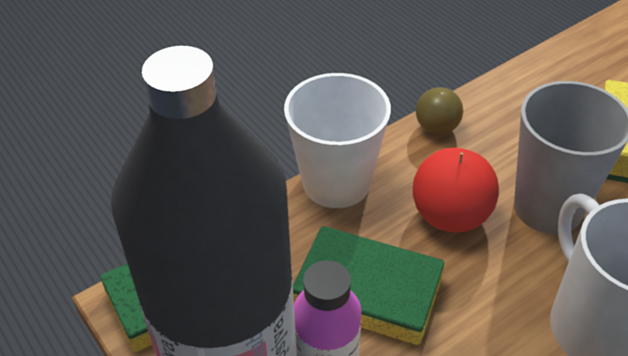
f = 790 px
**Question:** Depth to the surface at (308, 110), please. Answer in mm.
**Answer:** 686 mm.

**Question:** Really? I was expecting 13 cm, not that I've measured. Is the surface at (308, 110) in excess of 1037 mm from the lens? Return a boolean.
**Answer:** False

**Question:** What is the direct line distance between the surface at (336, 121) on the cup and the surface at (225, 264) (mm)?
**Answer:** 349 mm.

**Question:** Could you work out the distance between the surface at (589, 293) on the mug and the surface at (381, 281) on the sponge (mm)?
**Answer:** 153 mm.

